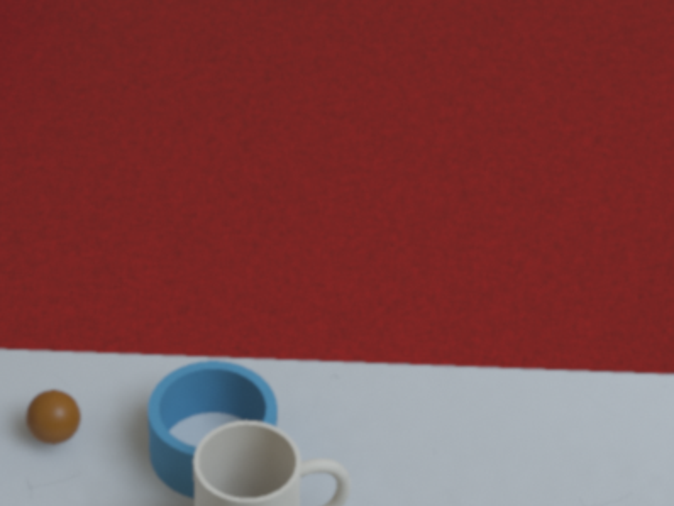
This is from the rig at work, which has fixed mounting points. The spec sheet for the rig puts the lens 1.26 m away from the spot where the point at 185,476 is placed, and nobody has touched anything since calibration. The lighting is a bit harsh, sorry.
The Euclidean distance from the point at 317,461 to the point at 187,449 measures 0.08 m.
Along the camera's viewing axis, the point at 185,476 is 1.26 m out.
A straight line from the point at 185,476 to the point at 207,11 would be 1.3 m long.
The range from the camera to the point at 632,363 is 2.15 m.
